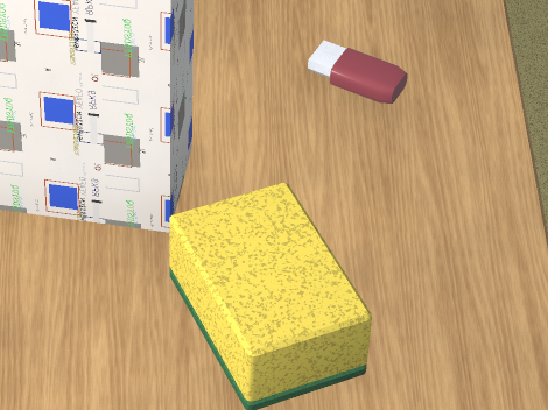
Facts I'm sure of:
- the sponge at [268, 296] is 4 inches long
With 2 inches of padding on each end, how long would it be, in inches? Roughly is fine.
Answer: 8 inches
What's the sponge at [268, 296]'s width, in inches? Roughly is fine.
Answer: 3 inches
